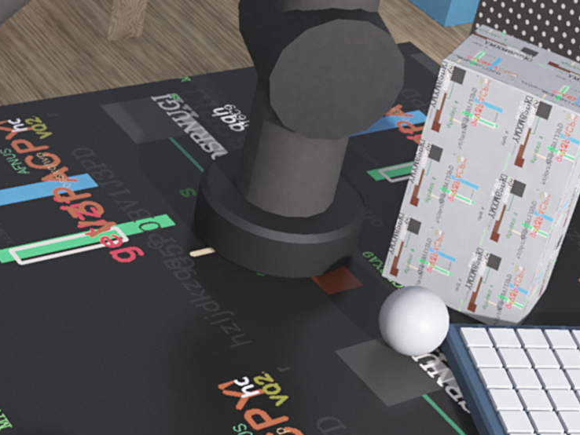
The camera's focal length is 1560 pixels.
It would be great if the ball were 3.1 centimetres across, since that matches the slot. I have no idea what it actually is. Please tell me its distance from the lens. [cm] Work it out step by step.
True size ~ 4.2 cm
Edge pixels: (379, 320), (448, 320)
Size in the image = 448 - 379 = 69 px
Distance from the camera = focal length * true size / size in the image = 1560 * 4.2 / 69 = 95.0 cm
